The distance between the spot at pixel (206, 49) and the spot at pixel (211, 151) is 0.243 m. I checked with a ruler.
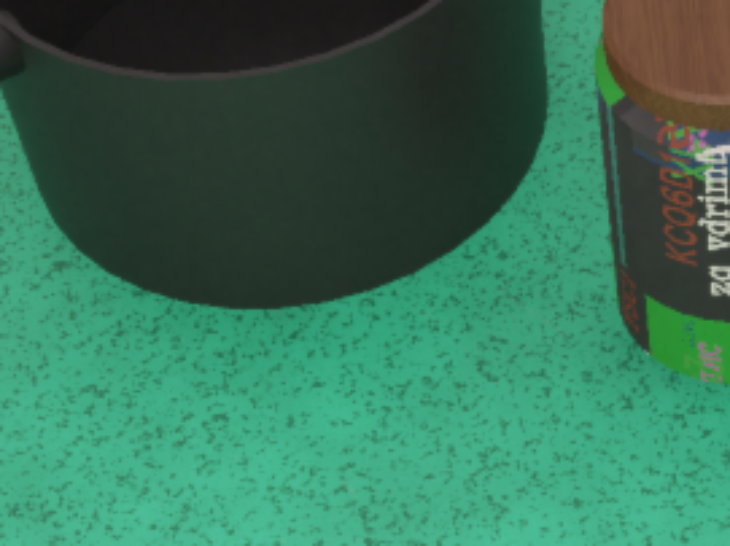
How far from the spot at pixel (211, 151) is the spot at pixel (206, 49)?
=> 0.243 m
